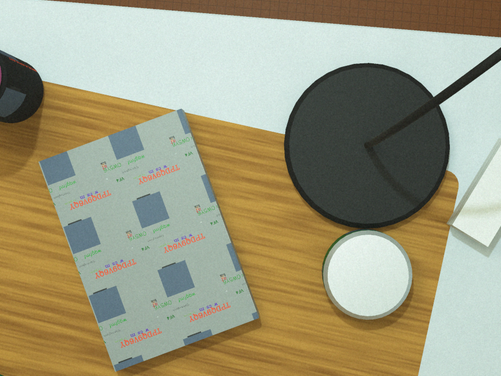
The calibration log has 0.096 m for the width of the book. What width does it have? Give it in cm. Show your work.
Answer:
Actual span ≈ 9.6 cm (given)
No estimate is needed, so the answer is 9.6 cm.
